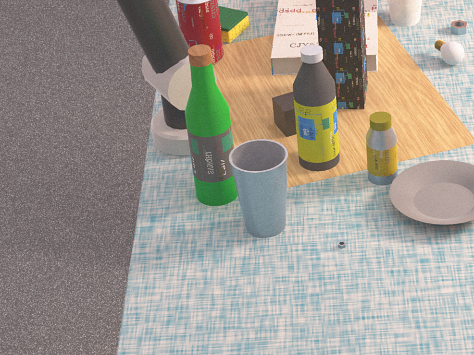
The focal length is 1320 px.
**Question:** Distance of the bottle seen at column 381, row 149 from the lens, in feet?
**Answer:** 5.9 feet

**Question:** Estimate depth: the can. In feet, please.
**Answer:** 6.9 feet

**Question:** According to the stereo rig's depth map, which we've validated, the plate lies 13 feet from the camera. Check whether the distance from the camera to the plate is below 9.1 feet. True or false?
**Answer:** false

